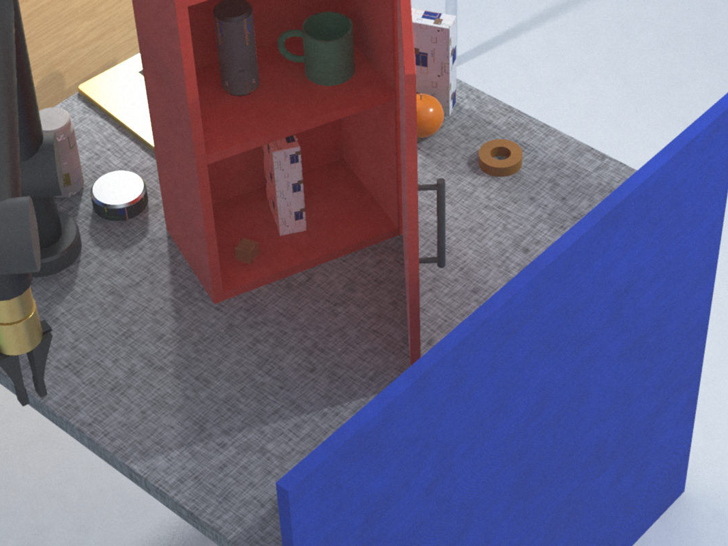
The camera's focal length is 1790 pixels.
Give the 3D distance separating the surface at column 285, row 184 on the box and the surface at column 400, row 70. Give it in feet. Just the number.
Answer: 1.2
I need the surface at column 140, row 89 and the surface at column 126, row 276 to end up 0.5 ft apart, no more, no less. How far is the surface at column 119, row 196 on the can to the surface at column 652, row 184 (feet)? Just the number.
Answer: 2.7
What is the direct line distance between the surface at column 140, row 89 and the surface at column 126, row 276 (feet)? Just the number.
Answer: 1.4
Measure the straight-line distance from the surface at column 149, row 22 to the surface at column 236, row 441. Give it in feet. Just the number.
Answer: 1.9
